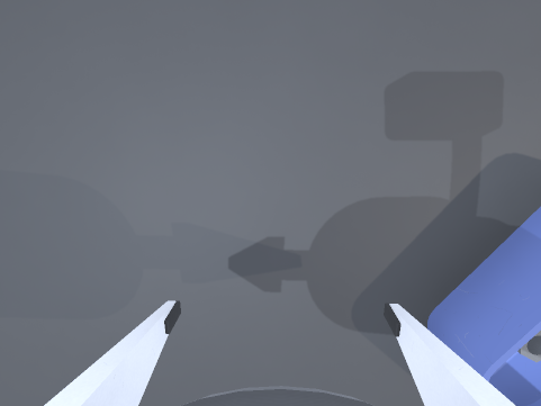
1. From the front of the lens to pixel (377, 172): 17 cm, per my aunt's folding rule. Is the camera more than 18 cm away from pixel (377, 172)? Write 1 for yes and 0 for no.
0
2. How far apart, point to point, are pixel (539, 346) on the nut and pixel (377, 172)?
15.7 cm
